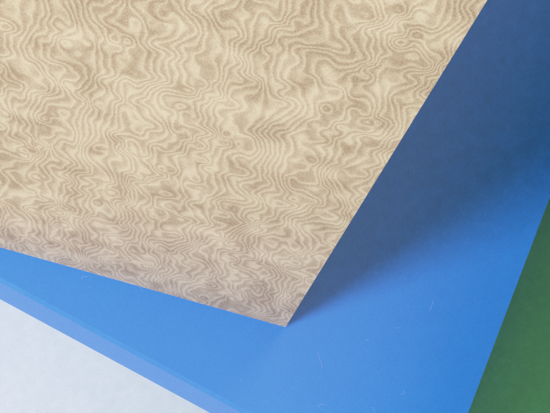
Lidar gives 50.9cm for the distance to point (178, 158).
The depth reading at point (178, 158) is 50.9cm.
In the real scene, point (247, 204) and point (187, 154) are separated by 4.6cm, point to point.
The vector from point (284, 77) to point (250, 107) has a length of 2.8cm.
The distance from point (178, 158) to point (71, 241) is 12.4cm.
